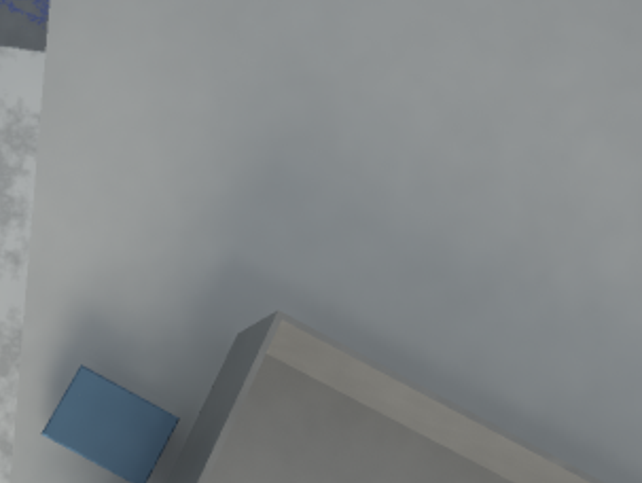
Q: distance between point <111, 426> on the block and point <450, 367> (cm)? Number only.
18.4
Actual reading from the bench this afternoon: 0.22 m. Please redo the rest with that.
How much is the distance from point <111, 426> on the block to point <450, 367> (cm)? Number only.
22
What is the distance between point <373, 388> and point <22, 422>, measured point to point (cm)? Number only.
19.4
